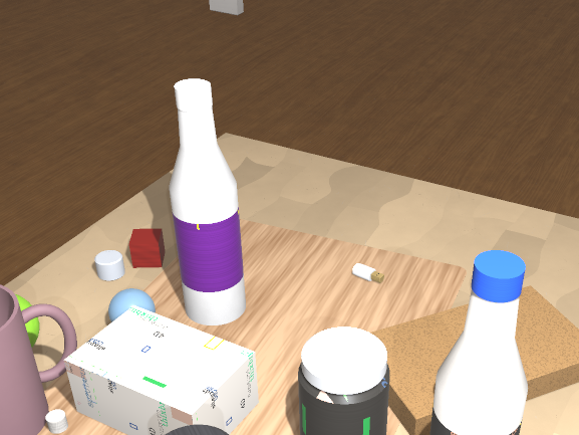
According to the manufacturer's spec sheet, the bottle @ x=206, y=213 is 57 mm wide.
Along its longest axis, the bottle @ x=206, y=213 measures 233 mm.
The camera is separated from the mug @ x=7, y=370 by 610 mm.
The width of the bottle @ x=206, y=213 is 57 mm.
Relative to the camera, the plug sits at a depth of 843 mm.
